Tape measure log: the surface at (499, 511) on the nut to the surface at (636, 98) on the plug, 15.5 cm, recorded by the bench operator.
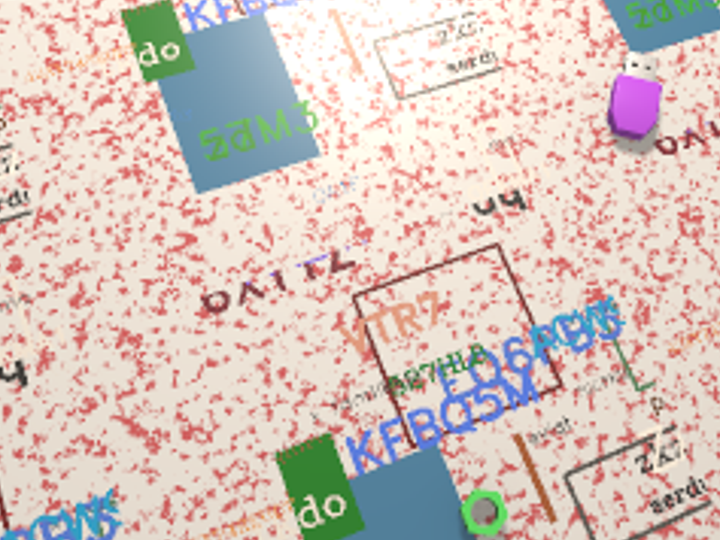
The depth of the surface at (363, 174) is 26.9 cm.
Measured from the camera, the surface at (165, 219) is 26.5 cm away.
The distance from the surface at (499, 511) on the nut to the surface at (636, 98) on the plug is 15.5 cm.
